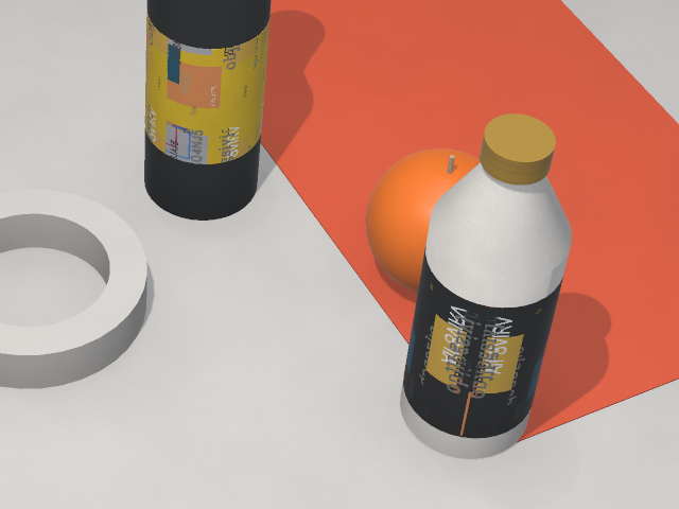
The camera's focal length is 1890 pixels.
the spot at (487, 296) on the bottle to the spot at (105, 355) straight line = 200 millimeters
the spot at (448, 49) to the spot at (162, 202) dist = 214 millimeters
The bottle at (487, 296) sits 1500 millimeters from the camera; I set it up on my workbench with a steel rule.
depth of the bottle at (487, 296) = 1500 millimeters
